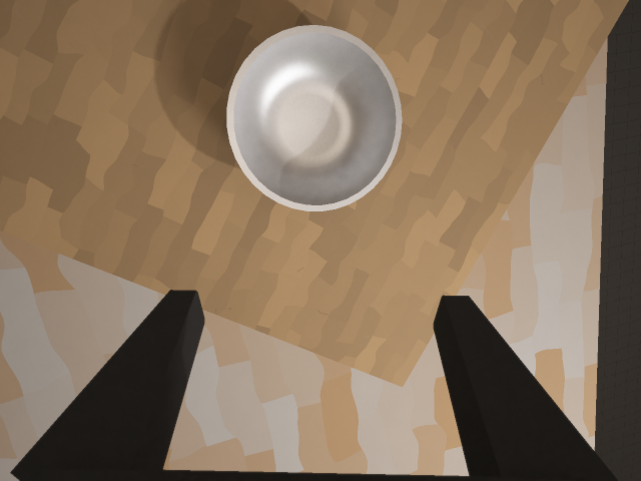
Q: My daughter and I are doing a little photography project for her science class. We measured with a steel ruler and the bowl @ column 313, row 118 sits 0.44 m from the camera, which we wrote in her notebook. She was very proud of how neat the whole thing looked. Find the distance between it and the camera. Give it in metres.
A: 0.44 m from the camera.
